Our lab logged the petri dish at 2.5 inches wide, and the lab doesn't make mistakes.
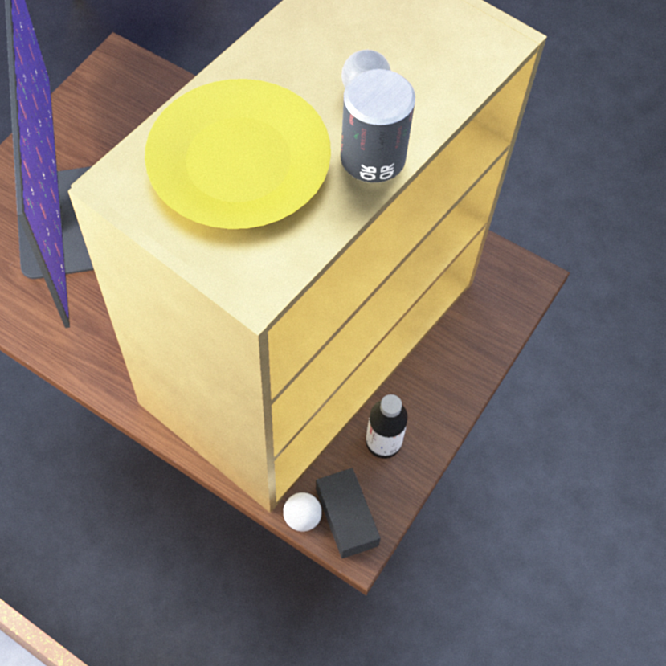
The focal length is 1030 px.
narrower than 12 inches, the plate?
yes
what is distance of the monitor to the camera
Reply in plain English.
Approximately 62 inches.
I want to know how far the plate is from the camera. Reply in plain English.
That's 46 inches.
